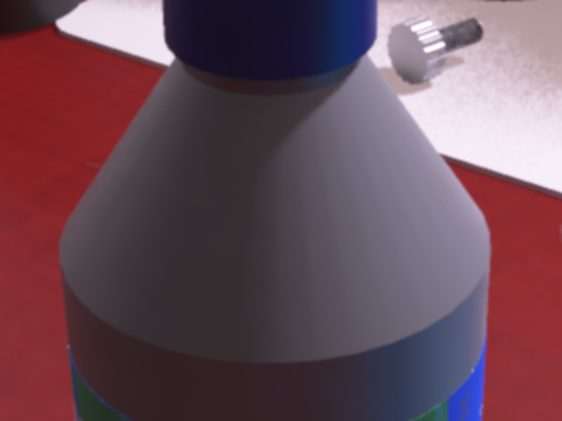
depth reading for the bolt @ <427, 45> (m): 0.53
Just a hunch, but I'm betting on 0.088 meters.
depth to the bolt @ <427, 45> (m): 0.53
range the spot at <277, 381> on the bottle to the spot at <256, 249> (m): 0.018
